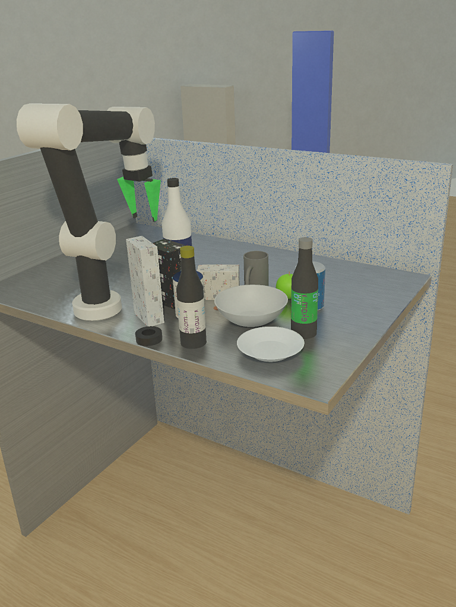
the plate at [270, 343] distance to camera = 5 feet
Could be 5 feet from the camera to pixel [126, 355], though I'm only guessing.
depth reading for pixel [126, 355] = 8 feet
